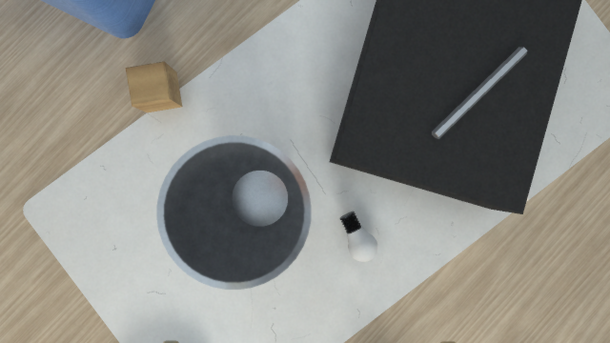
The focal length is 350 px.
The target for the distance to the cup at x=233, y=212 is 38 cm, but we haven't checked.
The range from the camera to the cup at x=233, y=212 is 25 cm.
